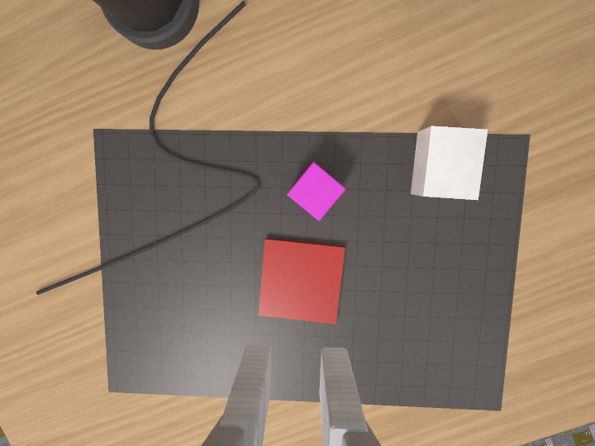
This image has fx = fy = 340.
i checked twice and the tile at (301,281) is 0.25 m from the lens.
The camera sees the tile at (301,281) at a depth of 0.25 m.
